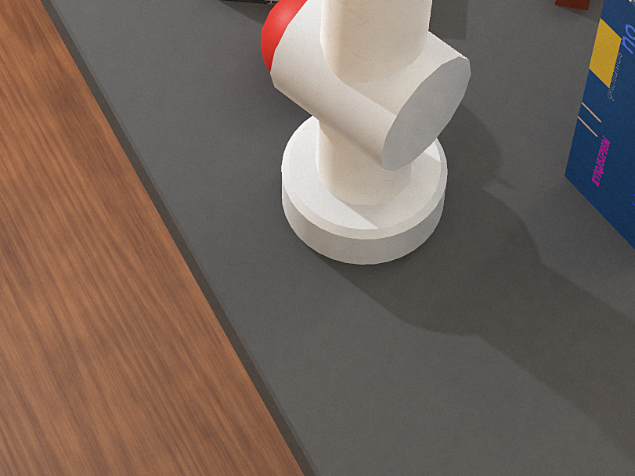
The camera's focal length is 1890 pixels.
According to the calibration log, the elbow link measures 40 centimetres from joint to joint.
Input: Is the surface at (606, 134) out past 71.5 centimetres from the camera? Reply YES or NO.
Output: YES
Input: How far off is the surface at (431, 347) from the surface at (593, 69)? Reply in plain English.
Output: About 17.4 centimetres.
